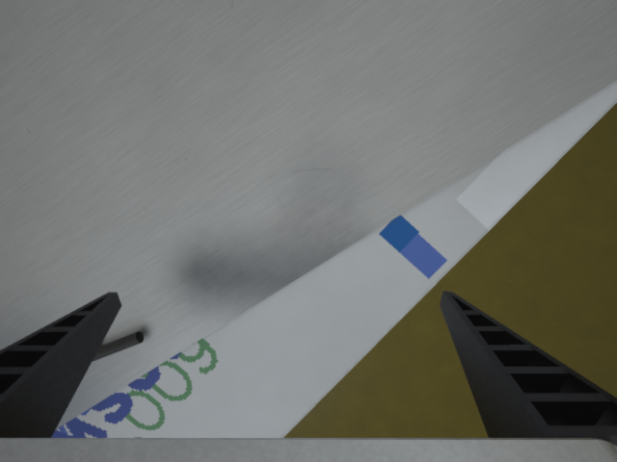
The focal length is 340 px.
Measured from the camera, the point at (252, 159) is 0.13 m away.
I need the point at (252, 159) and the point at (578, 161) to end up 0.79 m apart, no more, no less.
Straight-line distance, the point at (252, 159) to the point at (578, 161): 0.81 m.
